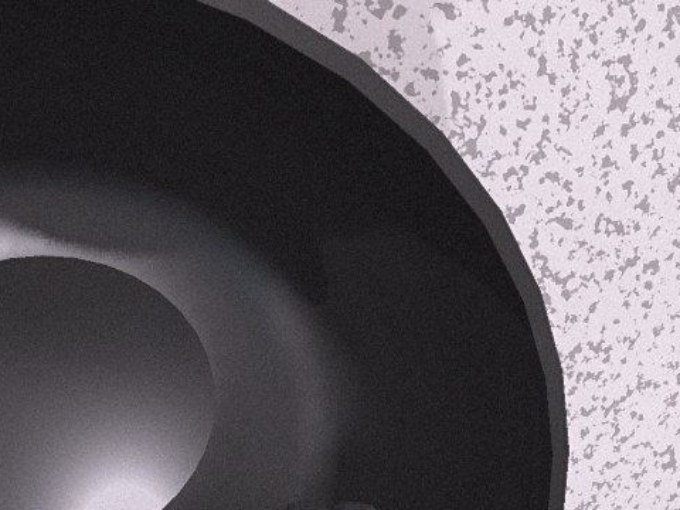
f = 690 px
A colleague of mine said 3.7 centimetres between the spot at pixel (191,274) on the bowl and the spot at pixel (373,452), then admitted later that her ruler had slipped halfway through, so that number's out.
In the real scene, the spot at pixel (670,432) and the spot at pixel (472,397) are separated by 10.4 centimetres, point to point.
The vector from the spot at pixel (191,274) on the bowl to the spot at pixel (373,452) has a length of 5.1 centimetres.
